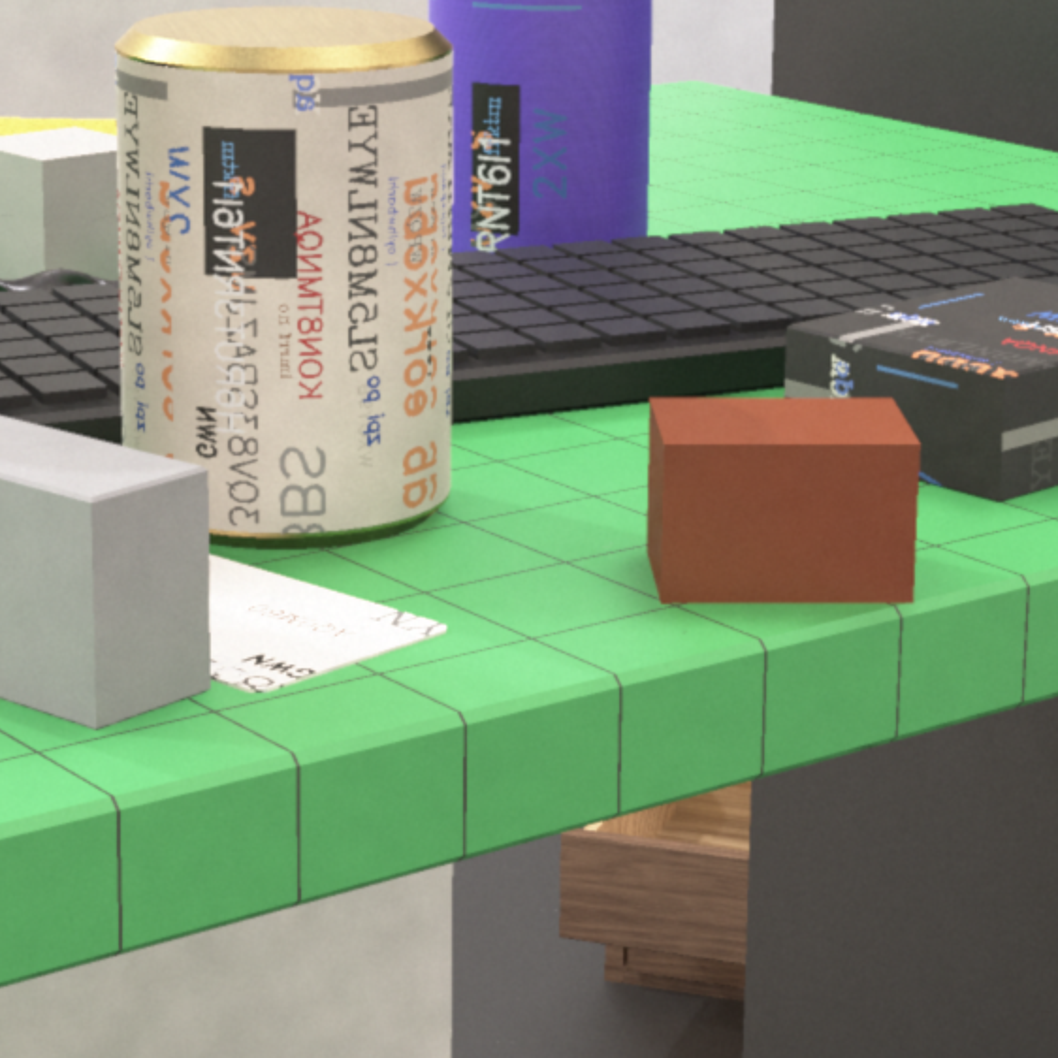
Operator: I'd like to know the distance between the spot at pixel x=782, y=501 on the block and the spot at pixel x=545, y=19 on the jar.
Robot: approximately 31.9 centimetres
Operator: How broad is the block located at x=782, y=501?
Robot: approximately 5.6 centimetres
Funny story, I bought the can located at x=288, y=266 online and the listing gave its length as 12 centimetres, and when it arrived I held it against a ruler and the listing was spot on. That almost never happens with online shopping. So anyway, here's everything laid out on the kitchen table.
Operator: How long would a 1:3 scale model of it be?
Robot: 4 centimetres
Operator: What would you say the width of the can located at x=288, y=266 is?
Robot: approximately 7.2 centimetres
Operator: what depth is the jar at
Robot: approximately 96.1 centimetres
